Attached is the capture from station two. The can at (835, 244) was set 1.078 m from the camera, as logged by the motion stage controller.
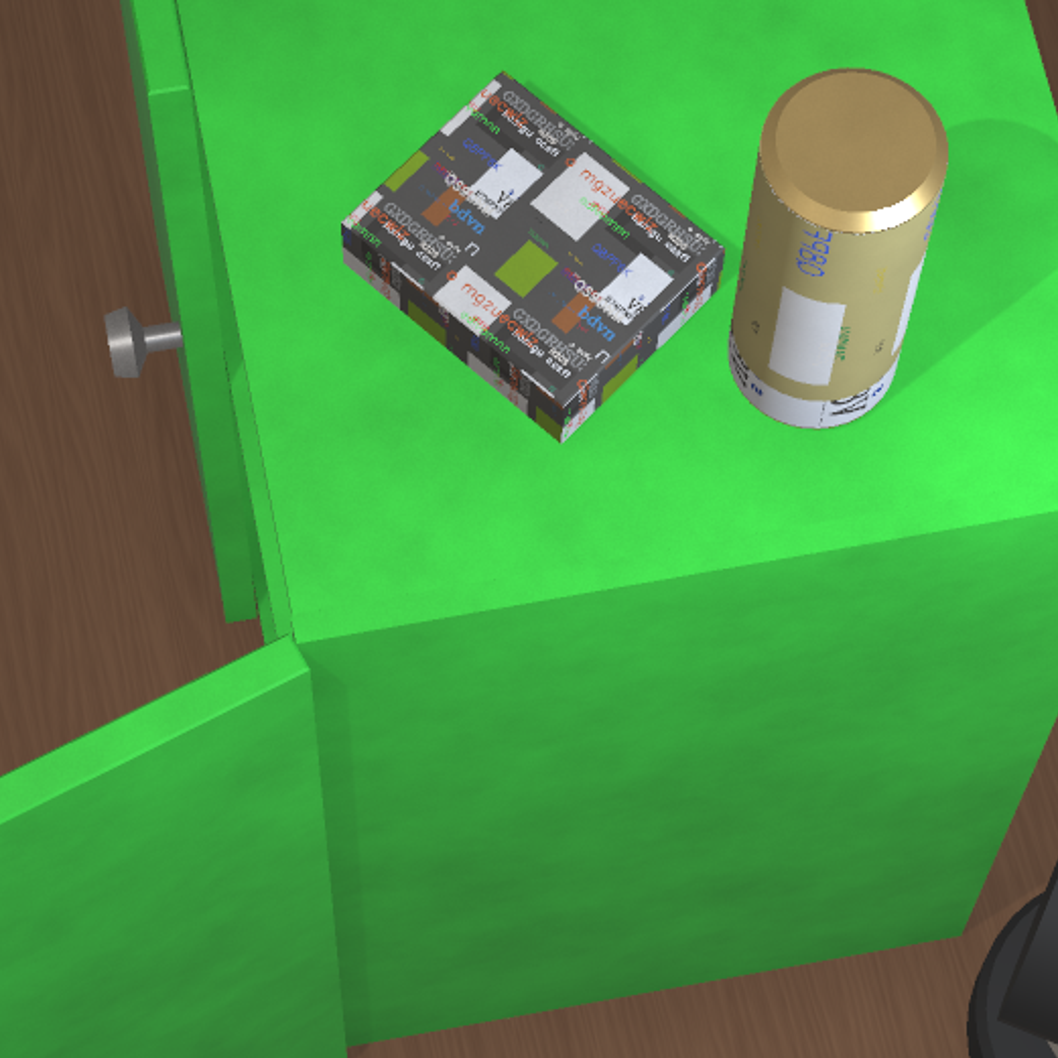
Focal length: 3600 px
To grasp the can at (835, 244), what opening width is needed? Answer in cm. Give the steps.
Distance from the camera: about 107.8 cm (given)
Endpoints: (746, 230), (921, 265)
Size in pixels = sqrt((921 - 746)^2 + (265 - 230)^2) = 178 px
Physical size = distance from the camera * size in pixels / focal length = 107.8 * 178 / 3600 = 5.3 cm
